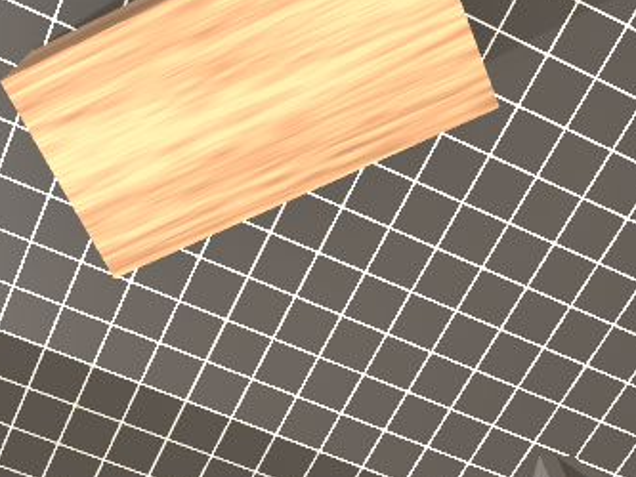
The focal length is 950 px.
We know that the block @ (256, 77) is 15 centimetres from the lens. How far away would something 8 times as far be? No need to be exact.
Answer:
120 centimetres
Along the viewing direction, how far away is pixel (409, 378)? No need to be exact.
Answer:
about 20 centimetres
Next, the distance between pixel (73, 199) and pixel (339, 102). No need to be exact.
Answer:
about 5 centimetres
